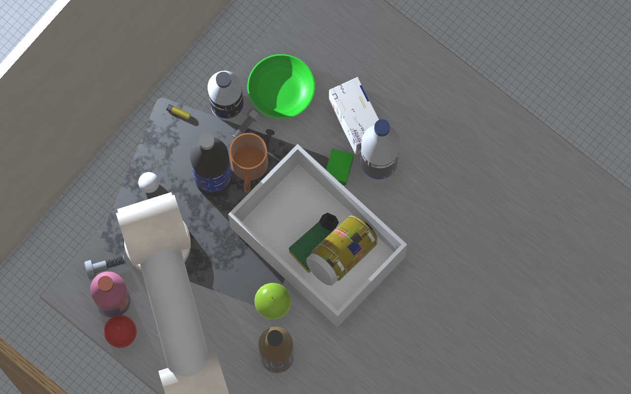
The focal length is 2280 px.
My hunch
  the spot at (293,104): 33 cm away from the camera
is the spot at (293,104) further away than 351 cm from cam Yes
